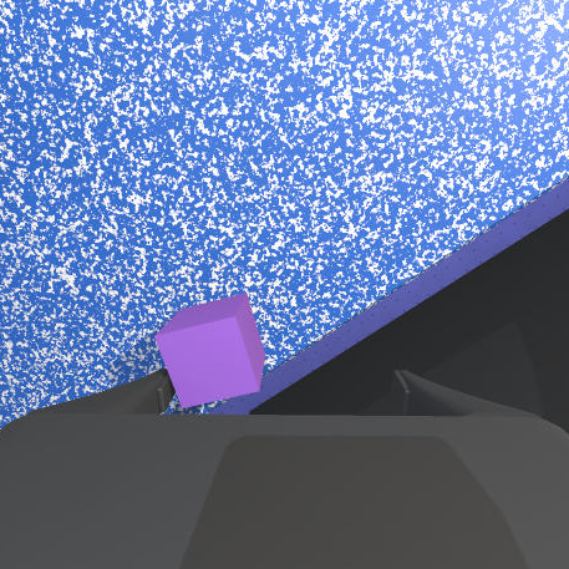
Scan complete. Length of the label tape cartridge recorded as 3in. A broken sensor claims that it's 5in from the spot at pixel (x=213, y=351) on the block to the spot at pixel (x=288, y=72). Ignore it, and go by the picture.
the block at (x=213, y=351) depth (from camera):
4.9in
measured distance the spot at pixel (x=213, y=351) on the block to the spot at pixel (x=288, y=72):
4.2in
